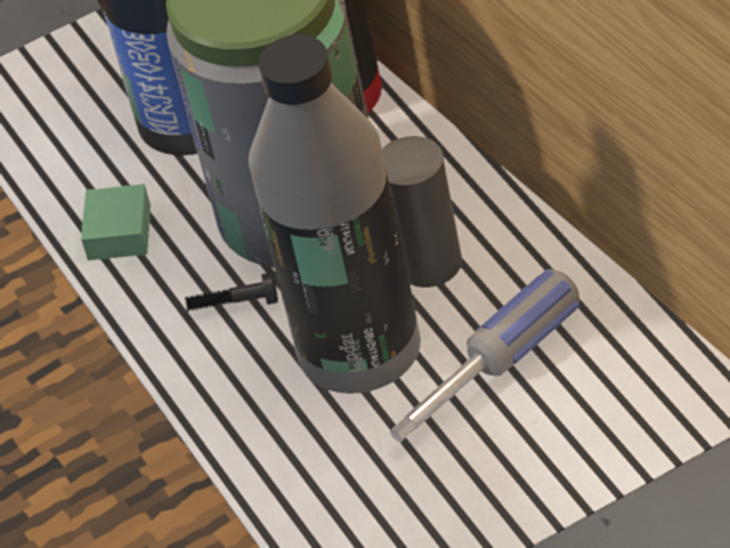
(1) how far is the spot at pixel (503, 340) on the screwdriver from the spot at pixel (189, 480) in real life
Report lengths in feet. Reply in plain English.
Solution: That's roughly 3.1 feet.
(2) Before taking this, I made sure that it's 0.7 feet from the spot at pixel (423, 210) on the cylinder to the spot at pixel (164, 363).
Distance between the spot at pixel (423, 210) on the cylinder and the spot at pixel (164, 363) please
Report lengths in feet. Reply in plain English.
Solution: You said it's 0.7 feet.
